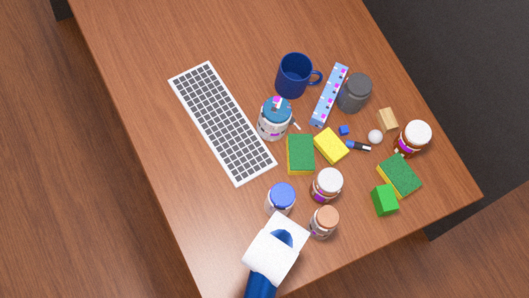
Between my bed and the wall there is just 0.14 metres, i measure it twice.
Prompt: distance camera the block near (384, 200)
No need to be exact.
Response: 1.6 metres

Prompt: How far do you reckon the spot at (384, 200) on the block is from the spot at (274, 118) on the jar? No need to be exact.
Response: 0.4 metres

